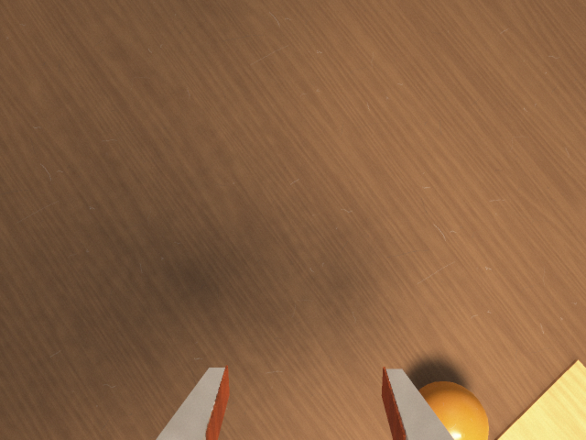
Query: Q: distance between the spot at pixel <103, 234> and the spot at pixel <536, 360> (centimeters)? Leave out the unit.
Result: 26.3
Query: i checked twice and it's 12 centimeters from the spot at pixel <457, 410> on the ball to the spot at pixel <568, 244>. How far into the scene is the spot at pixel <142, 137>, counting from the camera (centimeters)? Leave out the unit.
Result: 25
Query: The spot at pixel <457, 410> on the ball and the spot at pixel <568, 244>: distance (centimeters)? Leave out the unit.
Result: 12
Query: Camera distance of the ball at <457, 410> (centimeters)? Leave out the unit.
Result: 20.2
